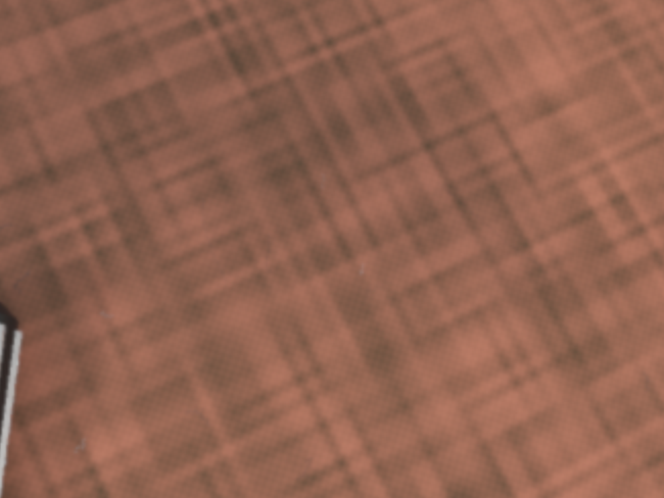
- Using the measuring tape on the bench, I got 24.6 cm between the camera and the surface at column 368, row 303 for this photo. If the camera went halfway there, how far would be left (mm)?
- 123 millimeters
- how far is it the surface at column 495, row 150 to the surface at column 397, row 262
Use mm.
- 32 millimeters
